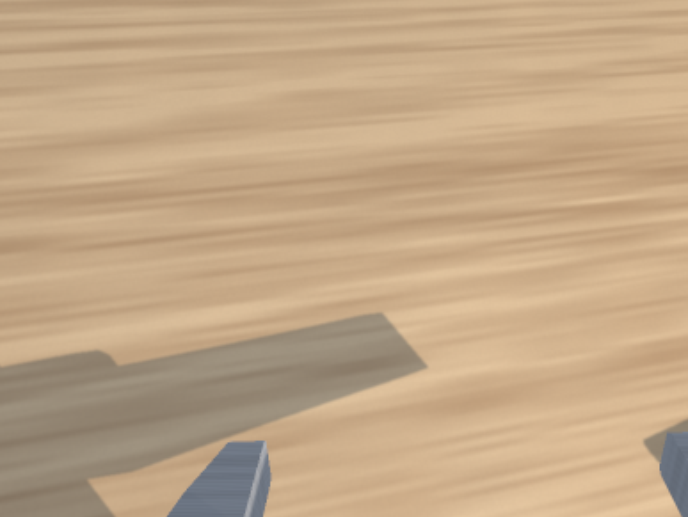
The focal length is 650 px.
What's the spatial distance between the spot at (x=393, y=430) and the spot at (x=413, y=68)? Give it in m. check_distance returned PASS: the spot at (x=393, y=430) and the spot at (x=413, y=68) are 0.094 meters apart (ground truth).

0.094 m

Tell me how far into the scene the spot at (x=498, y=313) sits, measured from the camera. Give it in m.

0.141 m

